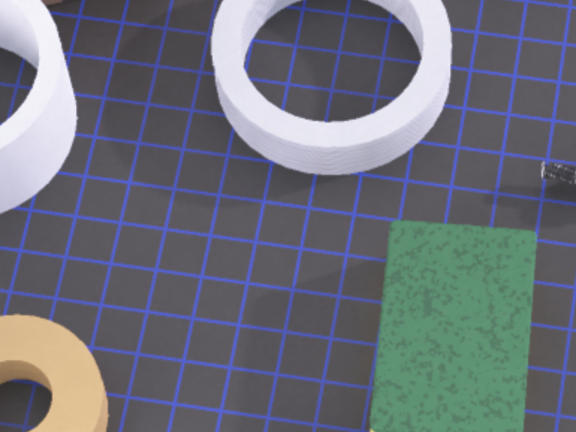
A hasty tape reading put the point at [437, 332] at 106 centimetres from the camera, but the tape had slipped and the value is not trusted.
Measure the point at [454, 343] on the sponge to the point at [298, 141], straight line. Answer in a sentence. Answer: Going straight from the point at [454, 343] on the sponge to the point at [298, 141] covers 11 centimetres.
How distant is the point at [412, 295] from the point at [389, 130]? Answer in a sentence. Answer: Between the point at [389, 130] and the point at [412, 295], the distance is 8 centimetres.
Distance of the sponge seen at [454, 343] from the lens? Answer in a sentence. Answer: The depth of the sponge seen at [454, 343] is 84 centimetres.
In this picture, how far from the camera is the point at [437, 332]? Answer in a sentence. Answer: Seen from the camera, the point at [437, 332] lies at a depth of 85 centimetres.
